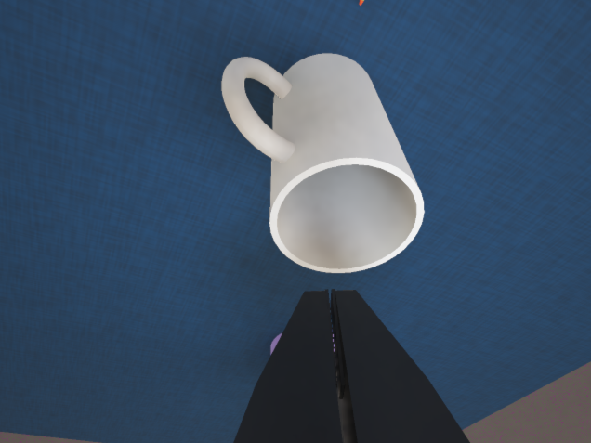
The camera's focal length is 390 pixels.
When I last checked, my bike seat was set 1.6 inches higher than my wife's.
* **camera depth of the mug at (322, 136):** 6.3 inches
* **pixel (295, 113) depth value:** 7.3 inches
